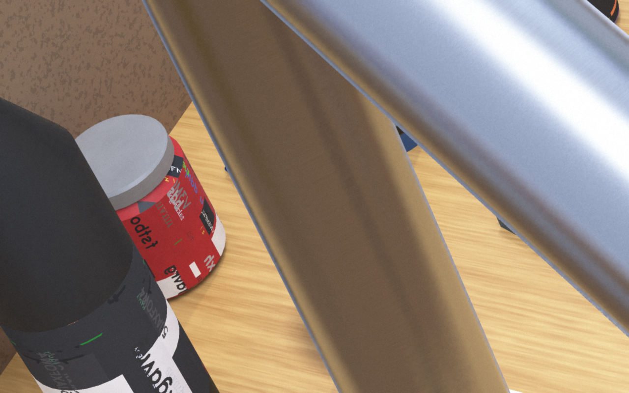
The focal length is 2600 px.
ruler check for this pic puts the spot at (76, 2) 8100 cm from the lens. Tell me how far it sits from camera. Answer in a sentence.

That 8100 cm doesn't fit this picture. I'd estimate 168 cm.

